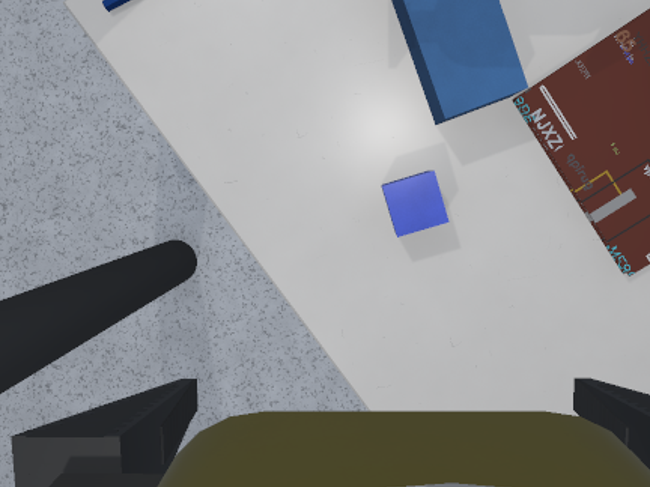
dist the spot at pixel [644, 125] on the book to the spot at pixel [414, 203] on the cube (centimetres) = 15.8
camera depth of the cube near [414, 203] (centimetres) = 34.1
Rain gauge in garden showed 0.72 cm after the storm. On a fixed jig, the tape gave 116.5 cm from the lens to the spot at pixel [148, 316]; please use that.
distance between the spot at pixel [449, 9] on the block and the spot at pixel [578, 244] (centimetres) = 17.7
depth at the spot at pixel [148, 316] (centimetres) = 116.5
